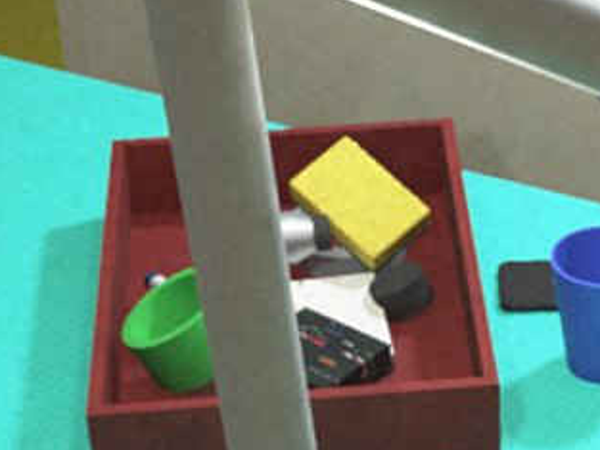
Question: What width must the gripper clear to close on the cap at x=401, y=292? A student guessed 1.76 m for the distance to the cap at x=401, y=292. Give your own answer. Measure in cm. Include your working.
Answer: Distance ≈ 174.2 cm
Edge pixels: (379, 303), (427, 279)
Span in pixels = sqrt((427 - 379)^2 + (303 - 279)^2) = 54 px
Focal length ≈ 2140 px
Actual span = distance * span in pixels / focal length = 174.2 * 54 / 2140 = 4.4 cm
